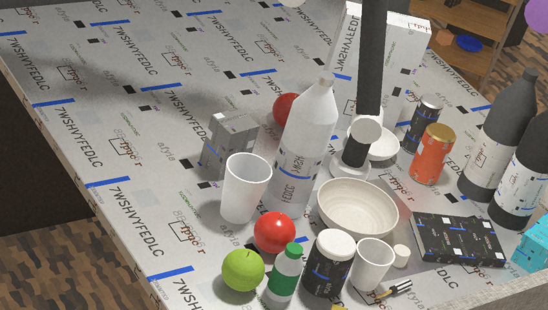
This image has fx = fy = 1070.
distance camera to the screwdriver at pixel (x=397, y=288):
1.98 meters
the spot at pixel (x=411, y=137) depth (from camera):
2.33 meters
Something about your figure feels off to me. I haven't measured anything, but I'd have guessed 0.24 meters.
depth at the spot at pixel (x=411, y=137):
2.33 meters
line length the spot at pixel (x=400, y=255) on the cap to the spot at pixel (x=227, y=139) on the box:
0.4 meters
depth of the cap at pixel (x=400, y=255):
2.03 meters
